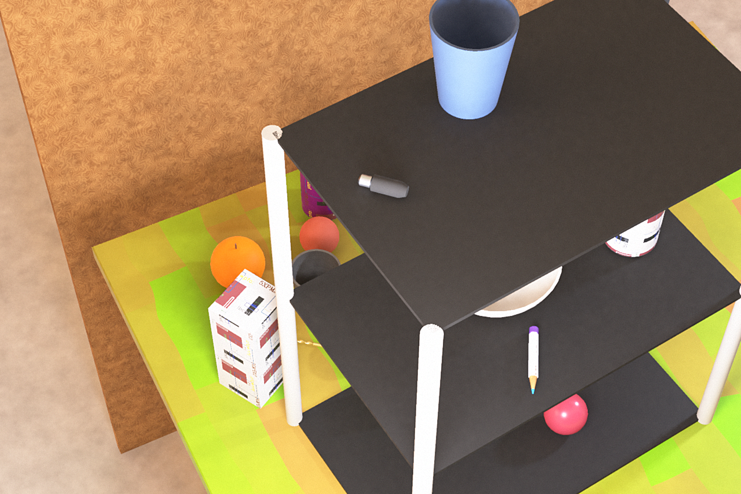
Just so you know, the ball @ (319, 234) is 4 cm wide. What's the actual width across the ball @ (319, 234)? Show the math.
Actual span ≈ 4.0 cm (given)
No estimate is needed, so the answer is 4.0 cm.
